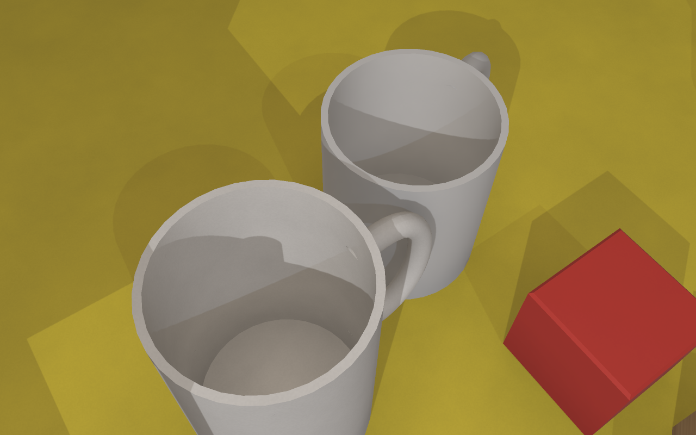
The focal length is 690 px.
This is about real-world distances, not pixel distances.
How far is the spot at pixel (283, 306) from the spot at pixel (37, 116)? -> 19.8 cm.
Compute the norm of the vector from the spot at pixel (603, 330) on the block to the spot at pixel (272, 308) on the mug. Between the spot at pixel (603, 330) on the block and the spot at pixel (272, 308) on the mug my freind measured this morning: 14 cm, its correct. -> 14 cm.
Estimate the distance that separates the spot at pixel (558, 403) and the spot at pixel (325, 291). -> 11.5 cm.
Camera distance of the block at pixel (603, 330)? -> 26.7 cm.
